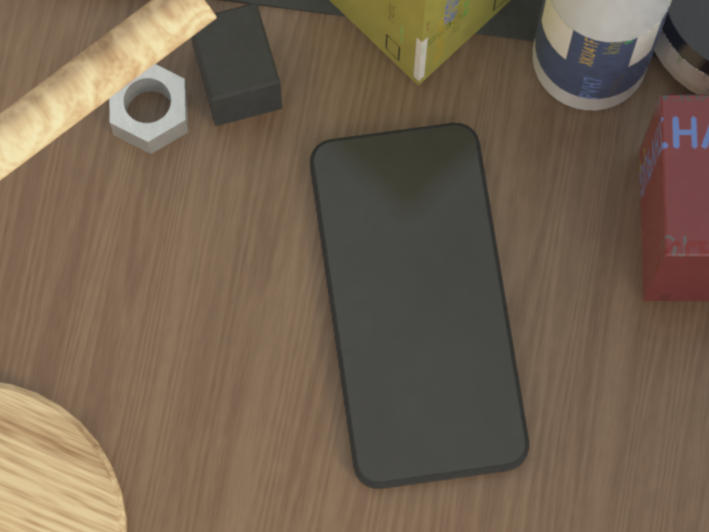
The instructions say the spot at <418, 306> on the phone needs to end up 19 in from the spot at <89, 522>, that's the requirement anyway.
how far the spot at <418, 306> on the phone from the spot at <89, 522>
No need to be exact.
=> From the spot at <418, 306> on the phone to the spot at <89, 522> it is 6 in.
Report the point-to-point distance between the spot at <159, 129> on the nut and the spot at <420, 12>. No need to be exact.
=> Measured in 3D, the distance from the spot at <159, 129> on the nut to the spot at <420, 12> is 5 in.
